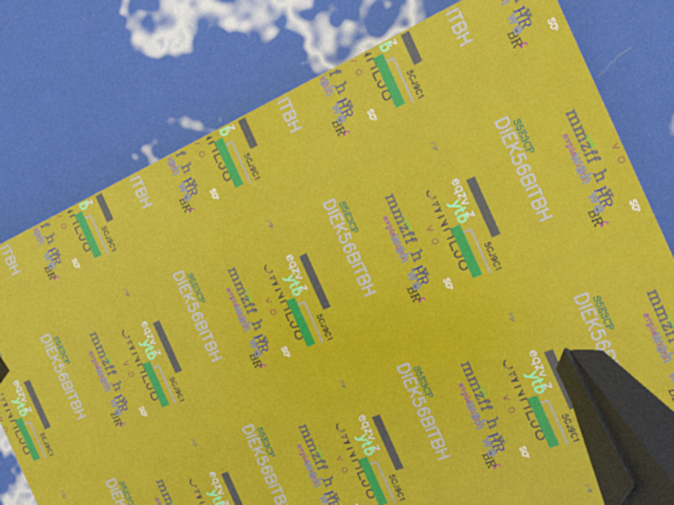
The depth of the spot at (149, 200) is 0.15 metres.
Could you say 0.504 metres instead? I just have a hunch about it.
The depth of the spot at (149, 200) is 0.15 metres.
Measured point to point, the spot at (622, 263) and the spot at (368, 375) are 0.078 metres apart.
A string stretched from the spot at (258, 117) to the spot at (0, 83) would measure 0.1 metres.
